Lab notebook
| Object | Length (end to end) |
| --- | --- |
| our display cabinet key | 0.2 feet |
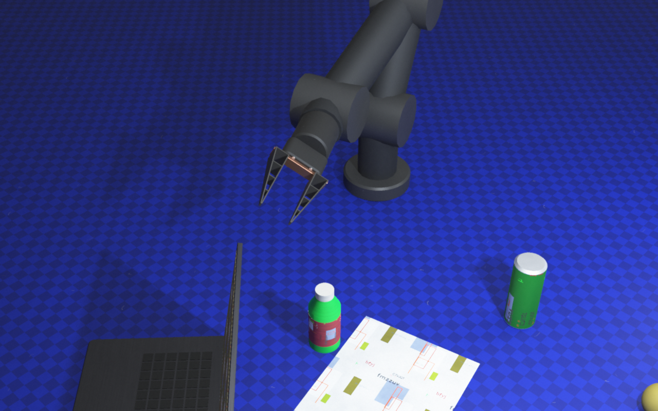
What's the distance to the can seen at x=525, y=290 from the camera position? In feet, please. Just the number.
4.5

